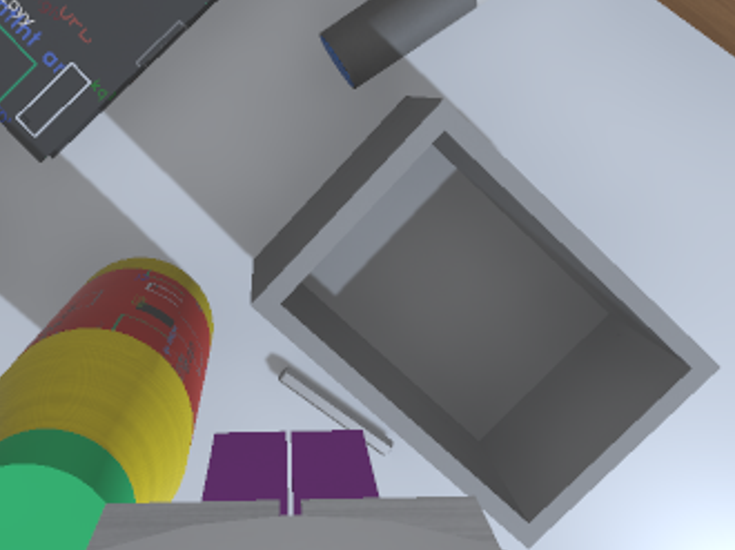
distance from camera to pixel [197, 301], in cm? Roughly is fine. Roughly 23 cm.
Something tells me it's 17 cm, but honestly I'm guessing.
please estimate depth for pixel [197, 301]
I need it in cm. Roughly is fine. The camera is 23 cm from pixel [197, 301].
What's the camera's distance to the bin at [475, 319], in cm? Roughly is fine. 25 cm or so.
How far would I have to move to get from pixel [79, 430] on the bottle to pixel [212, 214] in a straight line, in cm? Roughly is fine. roughly 11 cm
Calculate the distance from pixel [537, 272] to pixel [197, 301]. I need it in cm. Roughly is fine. My estimate is 10 cm.
